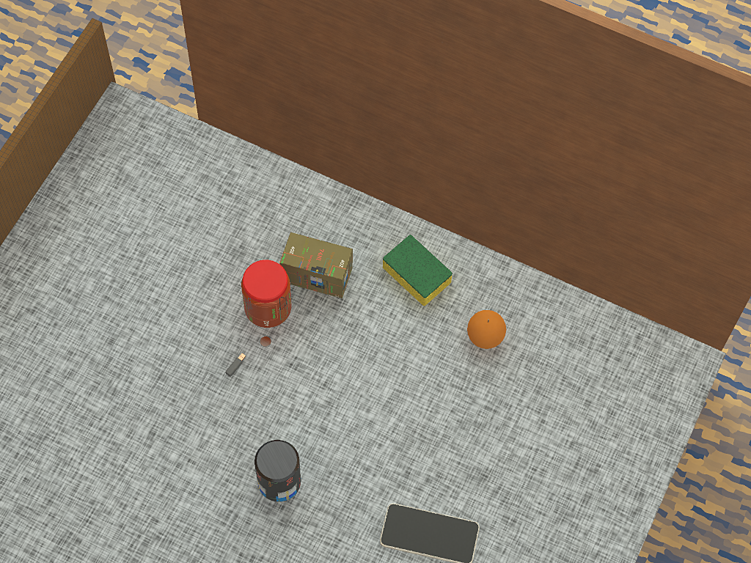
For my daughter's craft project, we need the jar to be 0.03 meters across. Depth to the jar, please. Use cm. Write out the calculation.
True span ~ 8.1 cm
Edge pixels: (243, 296), (289, 290)
Span in pixels = sqrt((289 - 243)**2 + (296 - 290)**2) = 46 px
Focal length ~ 1610 px
Depth = focal length * true span / span in pixels = 1610 * 8.1 / 46 = 283.5 cm
